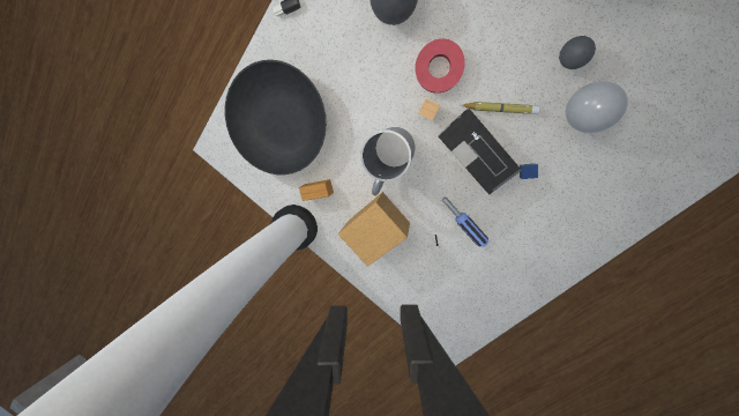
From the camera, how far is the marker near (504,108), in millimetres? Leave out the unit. 428
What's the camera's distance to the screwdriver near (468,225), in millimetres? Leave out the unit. 483
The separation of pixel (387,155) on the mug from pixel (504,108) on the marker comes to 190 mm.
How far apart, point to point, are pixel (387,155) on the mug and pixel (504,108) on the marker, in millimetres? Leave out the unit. 190
